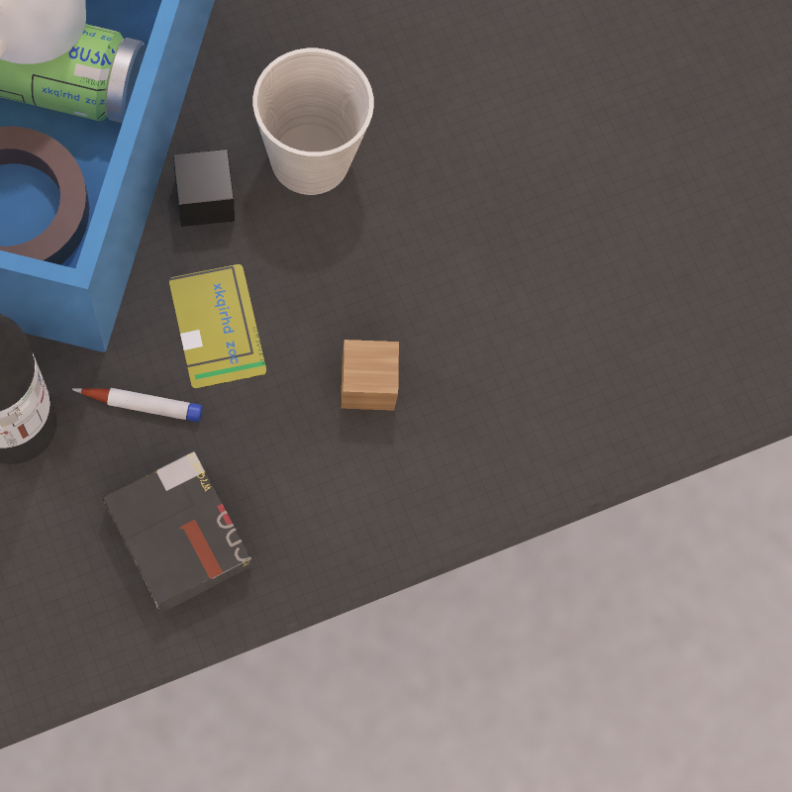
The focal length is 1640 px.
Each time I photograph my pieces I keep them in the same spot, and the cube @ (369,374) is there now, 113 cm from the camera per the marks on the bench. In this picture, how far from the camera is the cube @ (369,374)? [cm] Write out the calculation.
Distance ≈ 113.0 cm (from the question)
So the depth is 113.0 cm.
